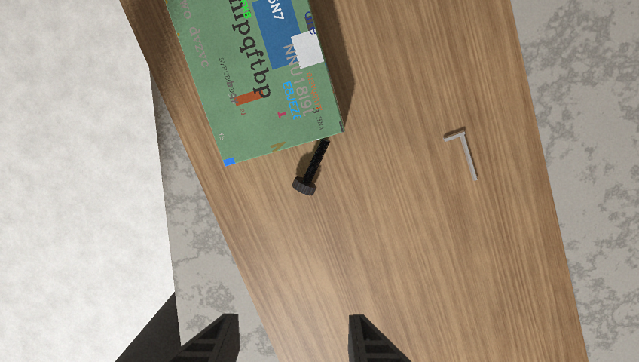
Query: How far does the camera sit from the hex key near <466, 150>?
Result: approximately 13.5 inches
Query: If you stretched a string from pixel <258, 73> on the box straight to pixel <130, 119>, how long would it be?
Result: approximately 38.4 inches
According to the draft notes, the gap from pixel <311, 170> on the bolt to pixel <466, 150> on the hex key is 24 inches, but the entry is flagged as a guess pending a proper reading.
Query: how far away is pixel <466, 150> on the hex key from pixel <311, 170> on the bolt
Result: approximately 6 inches
